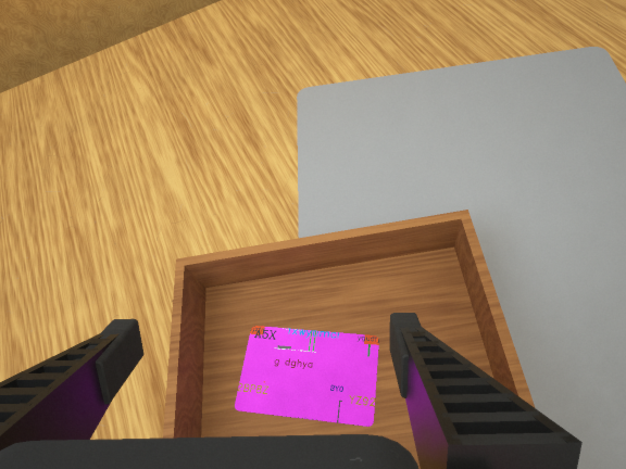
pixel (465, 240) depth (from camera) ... 26 cm.
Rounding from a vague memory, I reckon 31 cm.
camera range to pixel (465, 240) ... 26 cm.
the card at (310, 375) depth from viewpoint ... 27 cm.
